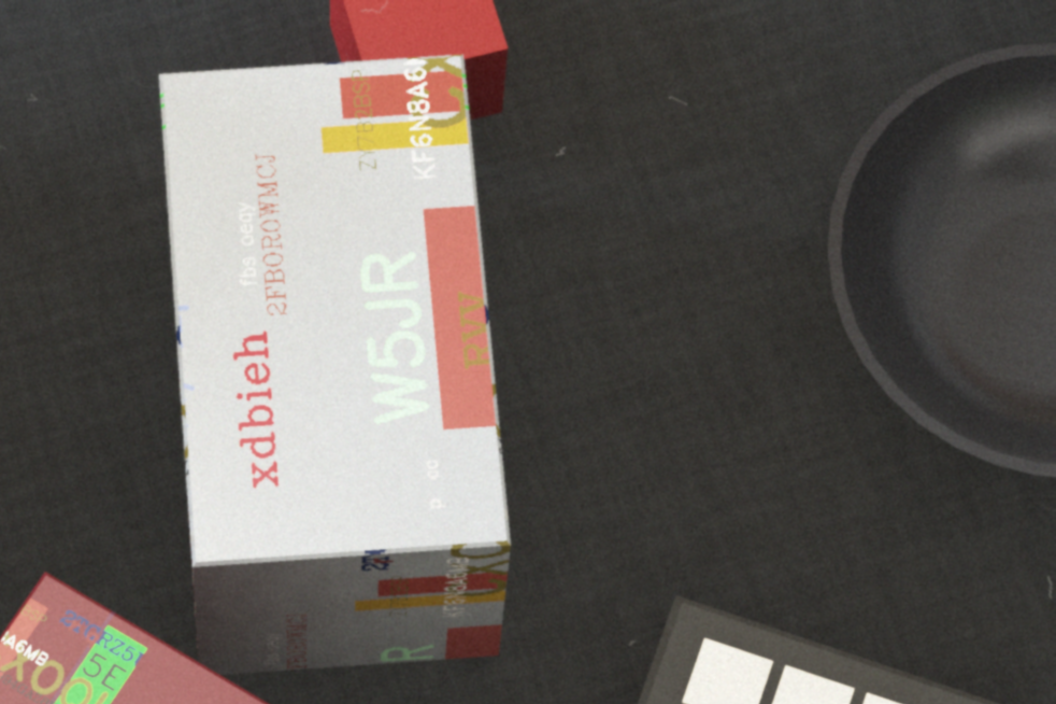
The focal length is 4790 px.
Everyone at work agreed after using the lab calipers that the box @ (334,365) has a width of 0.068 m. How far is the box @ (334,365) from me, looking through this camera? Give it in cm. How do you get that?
Physical size ≈ 6.8 cm (given)
Opposite edges: (178, 375), (492, 353)
Size in pixels = sqrt((492 - 178)^2 + (375 - 353)^2) = 315 px
Distance = focal length * physical size / size in pixels = 4790 * 6.8 / 315 = 103.4 cm
